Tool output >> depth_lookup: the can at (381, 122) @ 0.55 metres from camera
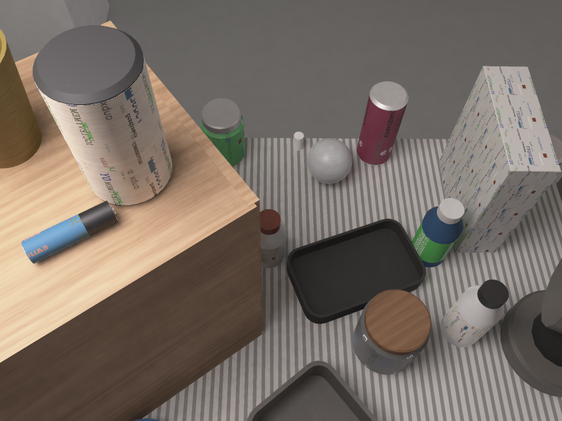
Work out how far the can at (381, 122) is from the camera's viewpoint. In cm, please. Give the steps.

Depth = 55.0 cm (as stated)
So the depth is 55.0 cm.
